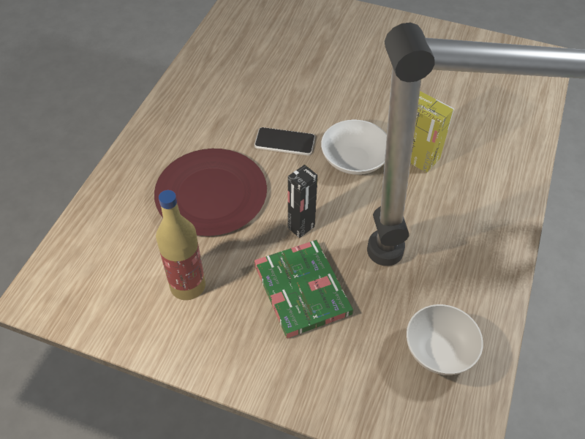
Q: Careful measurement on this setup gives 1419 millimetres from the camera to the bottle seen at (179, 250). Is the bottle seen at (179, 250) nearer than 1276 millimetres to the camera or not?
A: No
